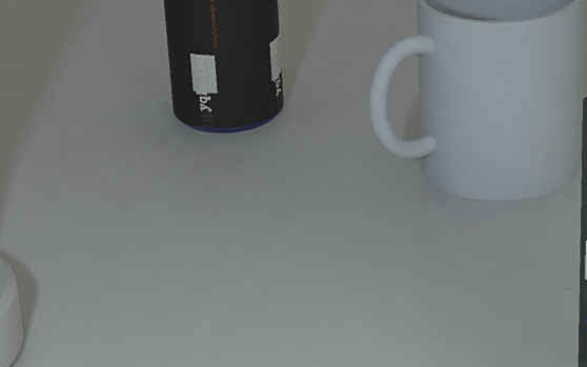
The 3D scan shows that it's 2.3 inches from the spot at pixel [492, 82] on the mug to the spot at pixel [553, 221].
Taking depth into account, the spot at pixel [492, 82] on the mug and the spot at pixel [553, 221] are 2.3 inches apart.
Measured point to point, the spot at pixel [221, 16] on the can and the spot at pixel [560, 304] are 8.1 inches apart.
